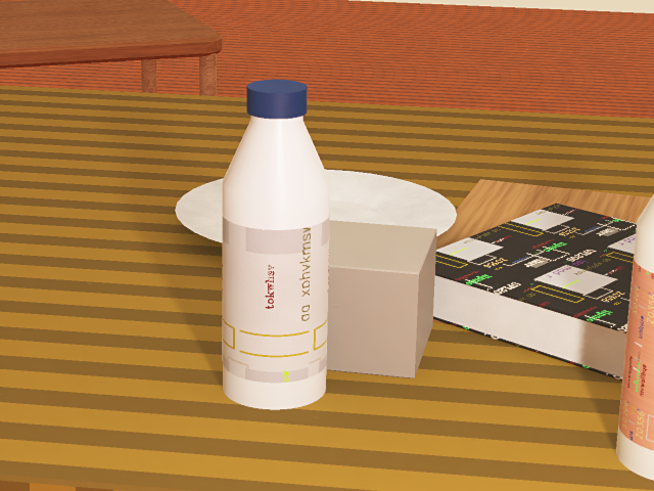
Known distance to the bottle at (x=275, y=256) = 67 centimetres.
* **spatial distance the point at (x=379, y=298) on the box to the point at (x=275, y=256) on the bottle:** 7 centimetres
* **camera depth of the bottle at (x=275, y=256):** 67 centimetres
